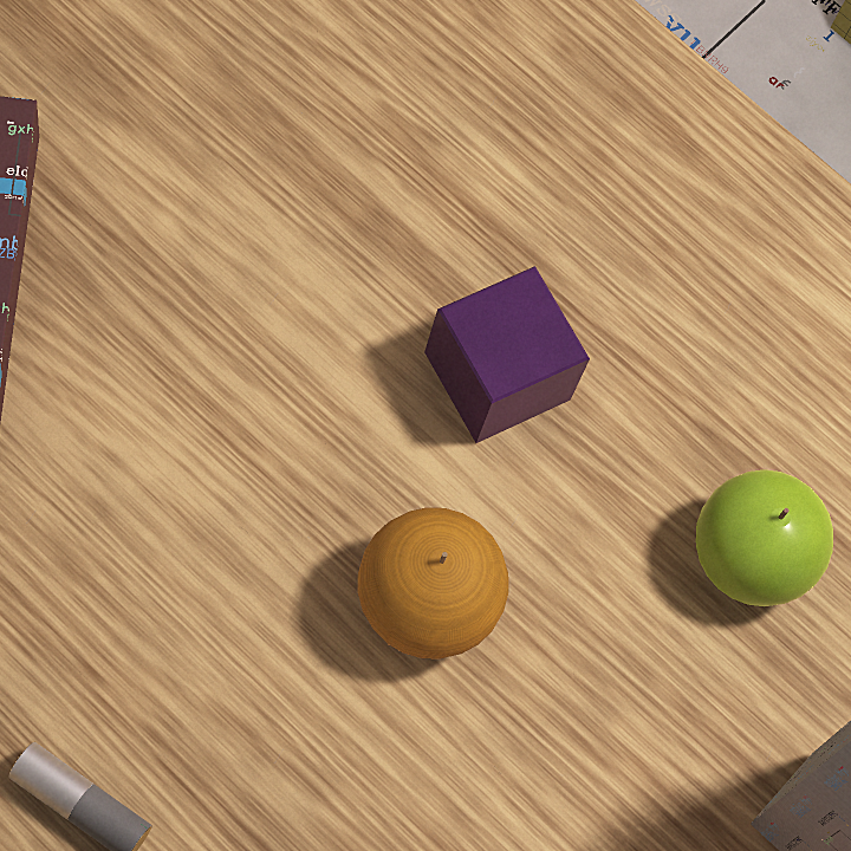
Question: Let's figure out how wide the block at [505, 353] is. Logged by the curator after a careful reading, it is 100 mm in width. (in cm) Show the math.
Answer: Physical size = 10.0 cm (from the question)
So the width is 10.0 cm.
